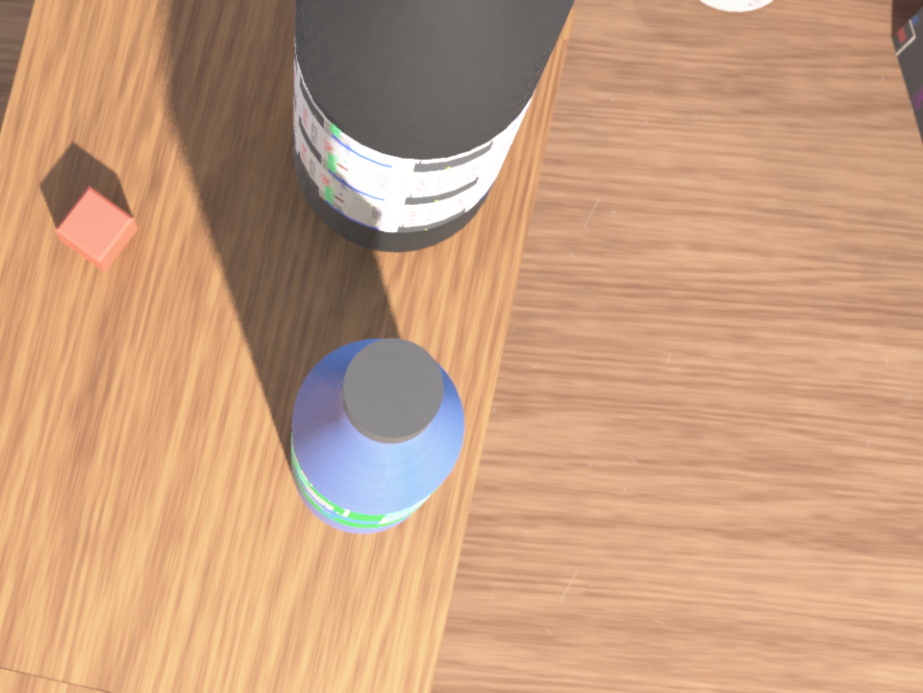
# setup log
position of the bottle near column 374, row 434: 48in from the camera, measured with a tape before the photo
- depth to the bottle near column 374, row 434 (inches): 48
